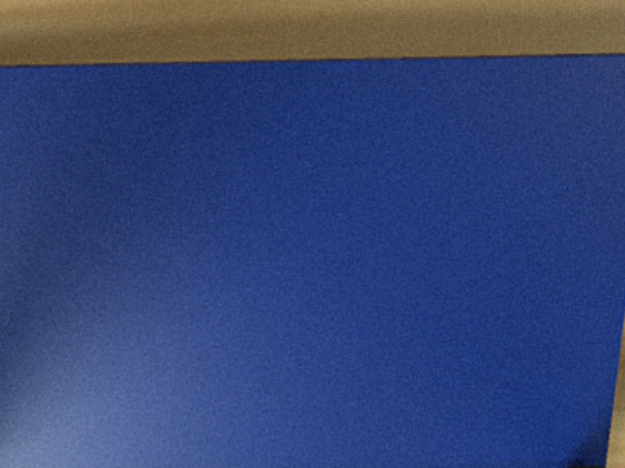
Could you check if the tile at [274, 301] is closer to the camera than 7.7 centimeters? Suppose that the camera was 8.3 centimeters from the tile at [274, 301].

no

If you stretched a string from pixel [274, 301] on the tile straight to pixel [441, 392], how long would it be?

2.4 centimeters

